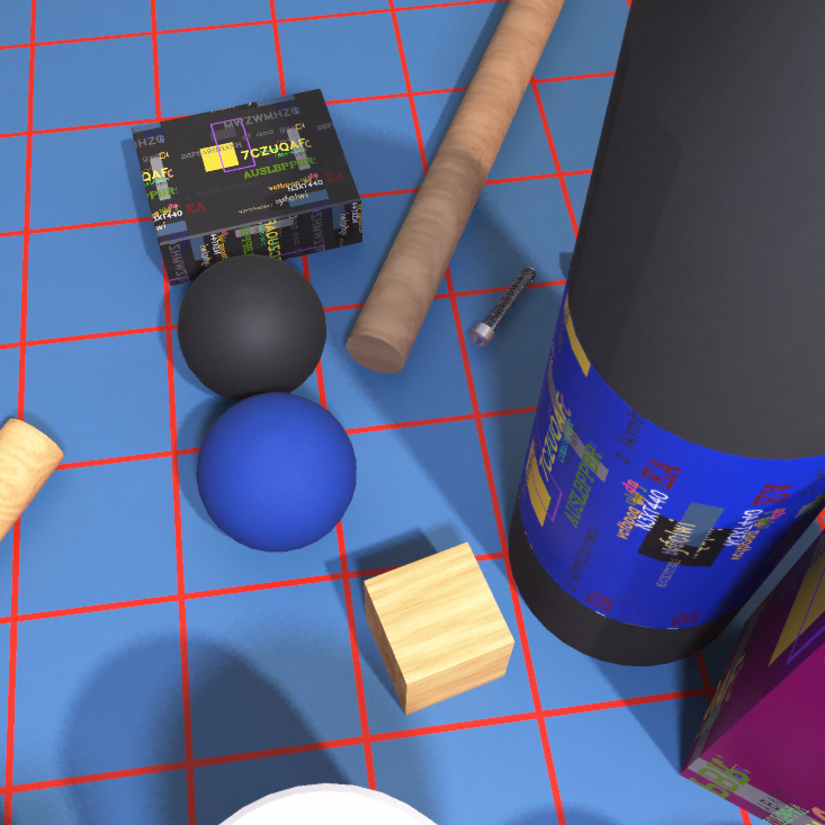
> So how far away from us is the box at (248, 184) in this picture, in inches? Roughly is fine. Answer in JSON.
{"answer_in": 18}
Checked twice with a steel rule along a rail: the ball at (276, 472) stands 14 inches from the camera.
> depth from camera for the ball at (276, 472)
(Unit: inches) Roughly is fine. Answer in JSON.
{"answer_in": 14}
